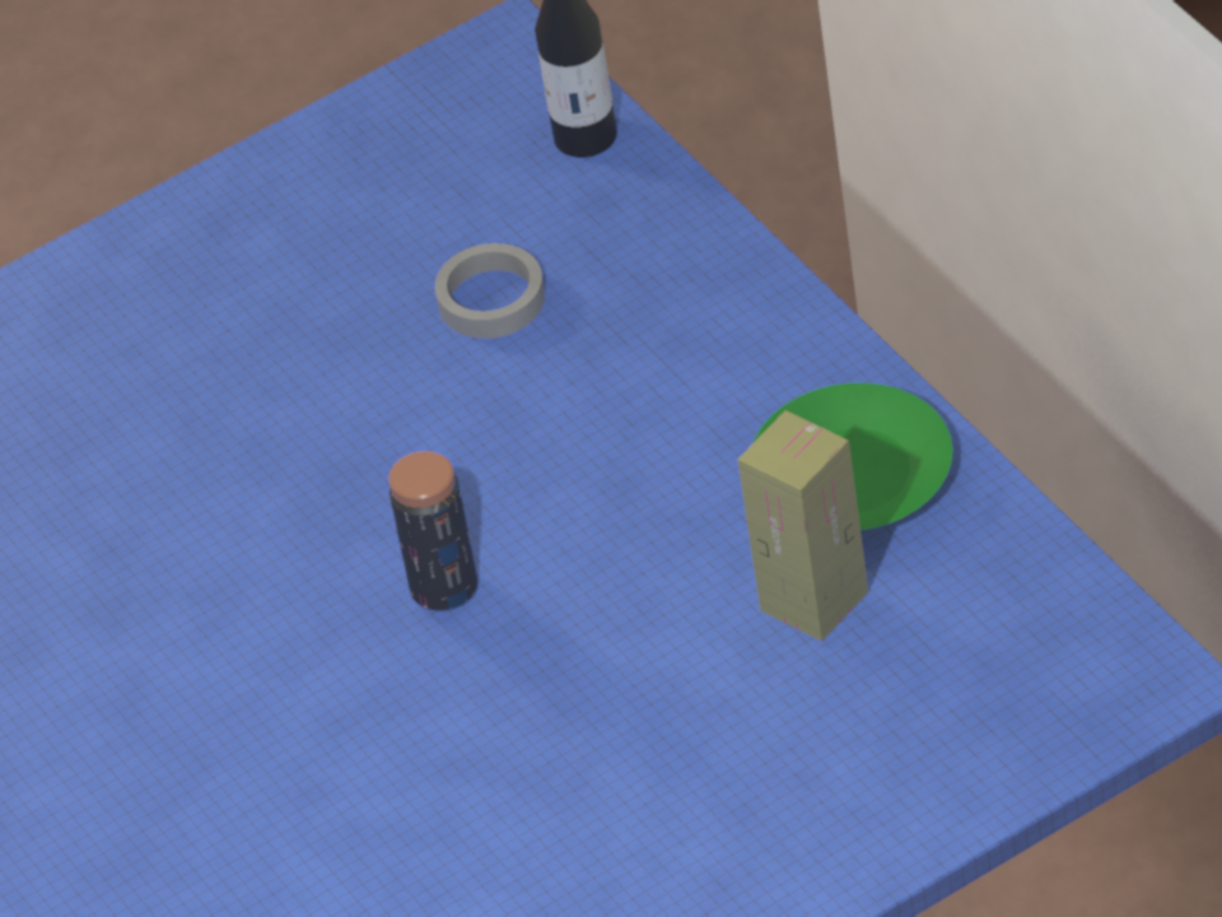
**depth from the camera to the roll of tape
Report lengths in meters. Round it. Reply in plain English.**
Roughly 5.6 meters from the viewpoint.

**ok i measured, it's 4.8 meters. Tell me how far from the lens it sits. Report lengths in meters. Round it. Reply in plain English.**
The depth is 4.8 meters.

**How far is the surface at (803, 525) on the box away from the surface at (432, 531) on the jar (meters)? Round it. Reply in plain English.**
Straight line: 0.3 meters.

